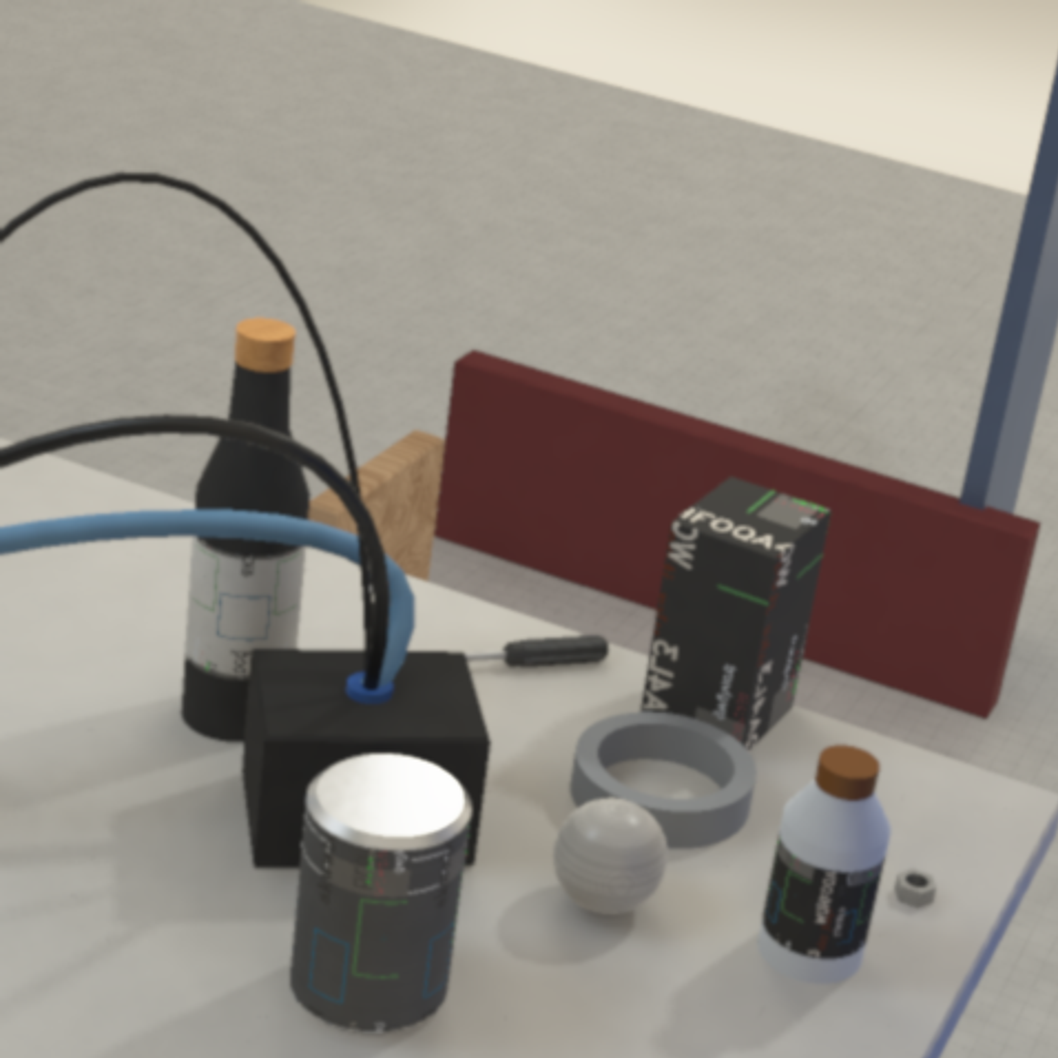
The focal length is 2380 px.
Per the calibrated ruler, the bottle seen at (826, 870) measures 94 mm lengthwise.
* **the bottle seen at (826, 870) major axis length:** 94 mm
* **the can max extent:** 98 mm
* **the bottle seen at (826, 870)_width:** 41 mm
